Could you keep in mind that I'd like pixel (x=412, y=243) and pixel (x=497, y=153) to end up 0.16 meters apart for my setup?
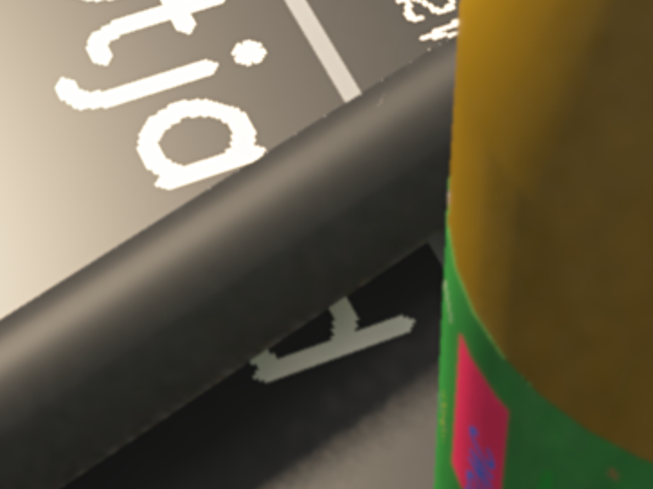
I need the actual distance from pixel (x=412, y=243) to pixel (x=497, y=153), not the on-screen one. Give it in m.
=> 0.158 meters
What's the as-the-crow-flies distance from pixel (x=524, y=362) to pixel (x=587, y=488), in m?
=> 0.014 meters
